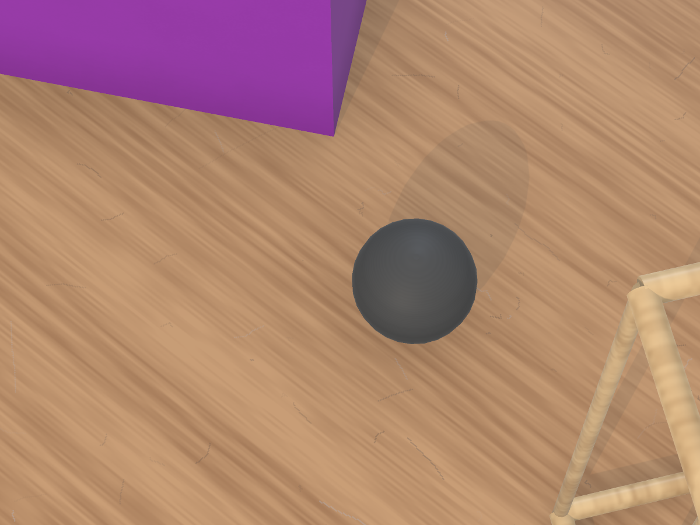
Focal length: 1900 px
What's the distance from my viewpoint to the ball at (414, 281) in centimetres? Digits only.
58.3
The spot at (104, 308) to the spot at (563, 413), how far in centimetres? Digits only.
15.3
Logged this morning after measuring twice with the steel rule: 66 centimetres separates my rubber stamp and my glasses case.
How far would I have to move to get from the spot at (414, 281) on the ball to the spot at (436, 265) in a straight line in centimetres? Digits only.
0.9
